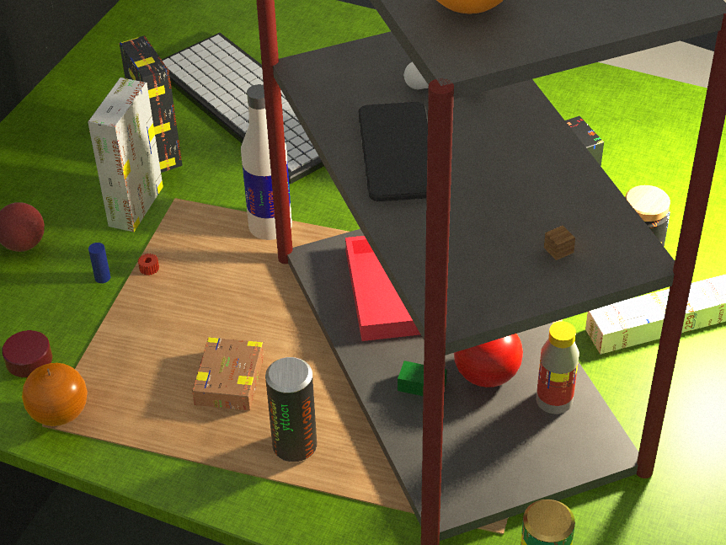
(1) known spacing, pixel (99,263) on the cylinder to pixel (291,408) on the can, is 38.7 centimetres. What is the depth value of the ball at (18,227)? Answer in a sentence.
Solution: The camera is 178.3 centimetres from the ball at (18,227).
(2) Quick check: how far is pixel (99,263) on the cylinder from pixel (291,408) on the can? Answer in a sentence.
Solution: It comes to 38.7 centimetres.
